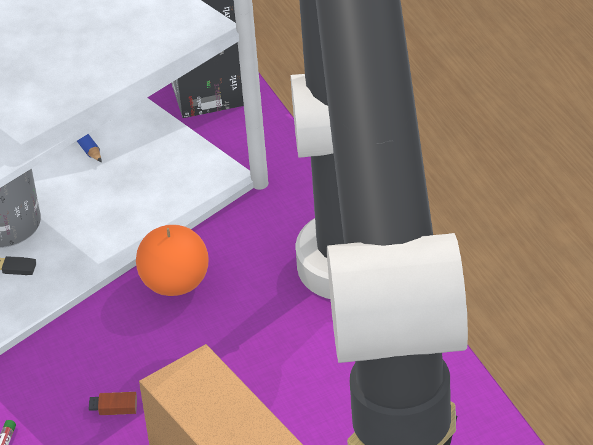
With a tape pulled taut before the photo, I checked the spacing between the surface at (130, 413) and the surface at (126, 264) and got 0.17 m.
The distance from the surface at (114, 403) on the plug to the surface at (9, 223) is 0.22 m.
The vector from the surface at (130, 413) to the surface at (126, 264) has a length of 0.17 m.
